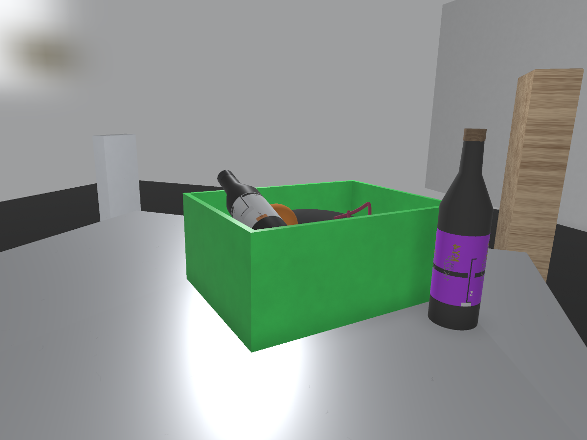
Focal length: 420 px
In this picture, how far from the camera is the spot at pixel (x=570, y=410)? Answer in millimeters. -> 472 millimeters
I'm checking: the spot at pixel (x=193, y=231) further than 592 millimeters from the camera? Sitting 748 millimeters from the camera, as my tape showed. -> yep
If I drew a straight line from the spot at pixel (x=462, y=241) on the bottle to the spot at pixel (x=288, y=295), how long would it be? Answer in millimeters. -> 265 millimeters
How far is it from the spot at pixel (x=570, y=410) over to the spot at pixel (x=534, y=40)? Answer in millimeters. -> 4958 millimeters
